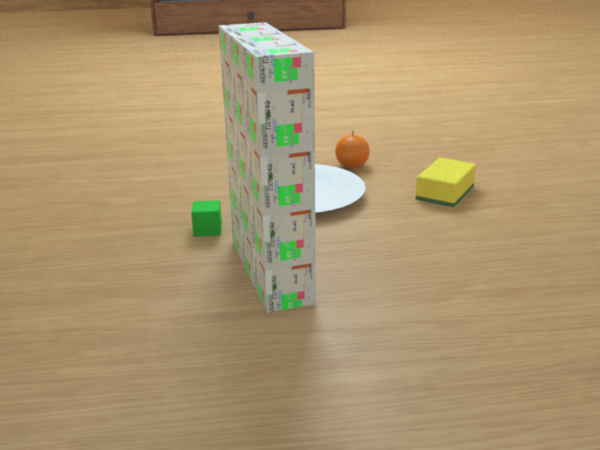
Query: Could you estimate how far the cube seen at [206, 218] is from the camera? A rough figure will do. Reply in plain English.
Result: The camera is 0.96 meters from the cube seen at [206, 218].
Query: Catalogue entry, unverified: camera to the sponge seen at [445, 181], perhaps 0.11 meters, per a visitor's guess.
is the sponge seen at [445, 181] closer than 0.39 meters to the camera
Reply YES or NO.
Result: NO
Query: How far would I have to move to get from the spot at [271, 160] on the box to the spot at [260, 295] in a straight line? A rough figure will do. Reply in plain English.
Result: Looks like 0.18 meters.
